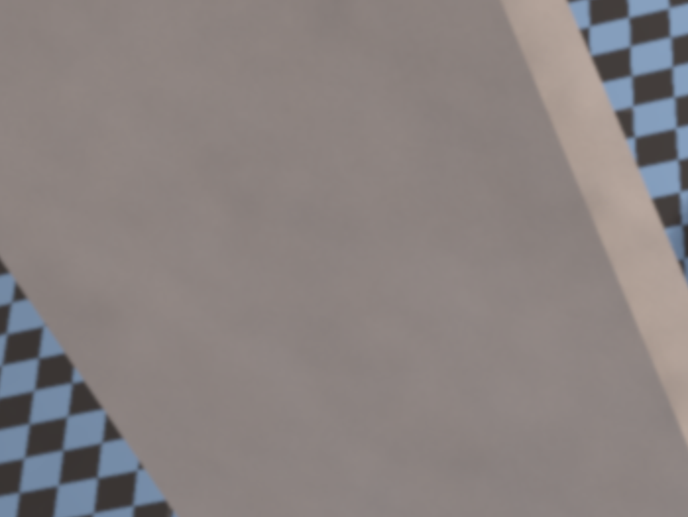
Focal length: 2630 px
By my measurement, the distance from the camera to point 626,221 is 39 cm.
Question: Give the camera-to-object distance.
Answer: 39 cm from the camera.

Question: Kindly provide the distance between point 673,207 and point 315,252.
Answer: 50 cm

